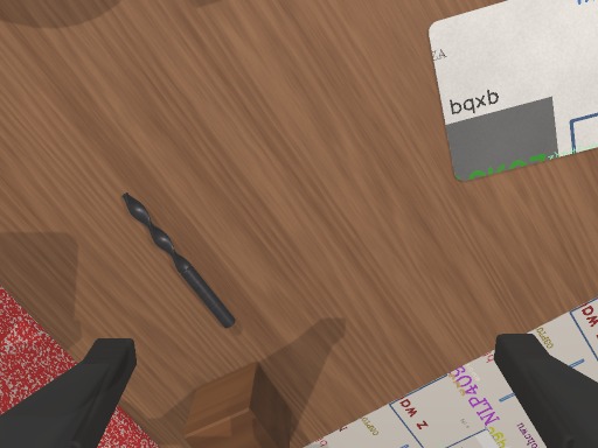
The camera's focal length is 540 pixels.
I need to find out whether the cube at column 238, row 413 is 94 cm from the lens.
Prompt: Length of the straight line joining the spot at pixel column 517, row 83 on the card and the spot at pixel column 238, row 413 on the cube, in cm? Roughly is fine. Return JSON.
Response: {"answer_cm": 15}

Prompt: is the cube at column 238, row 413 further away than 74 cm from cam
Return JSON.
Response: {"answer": false}

